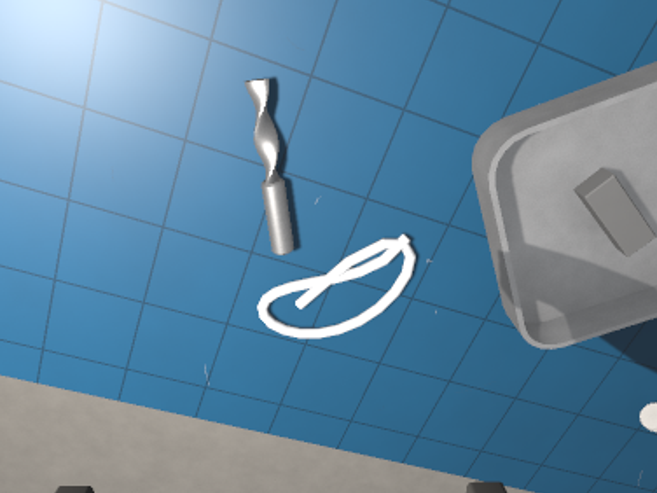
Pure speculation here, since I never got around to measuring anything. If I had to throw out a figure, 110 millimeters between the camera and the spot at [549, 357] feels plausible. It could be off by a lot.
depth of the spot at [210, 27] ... 270 millimeters
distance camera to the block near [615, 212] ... 314 millimeters
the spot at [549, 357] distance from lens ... 375 millimeters
